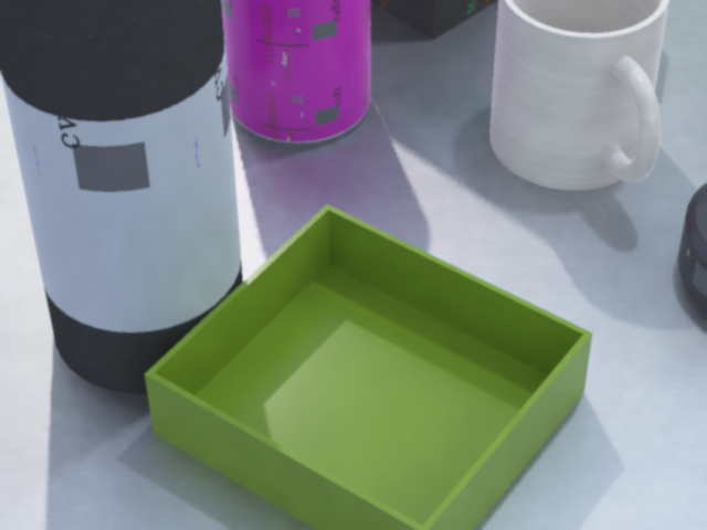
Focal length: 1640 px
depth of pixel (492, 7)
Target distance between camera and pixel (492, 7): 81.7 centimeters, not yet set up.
92.1 centimeters
